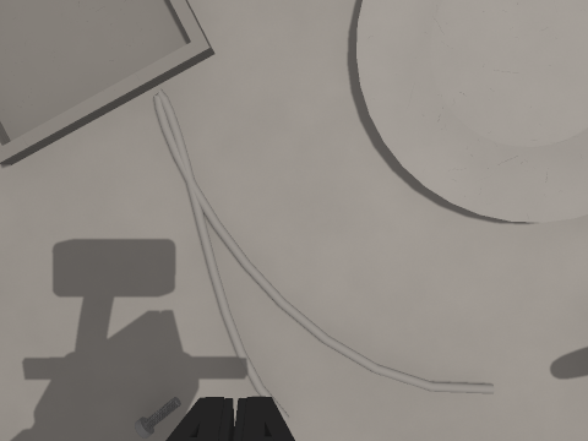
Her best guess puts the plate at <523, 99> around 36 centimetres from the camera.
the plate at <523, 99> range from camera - 33 centimetres
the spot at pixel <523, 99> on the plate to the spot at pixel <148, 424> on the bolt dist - 27.5 centimetres
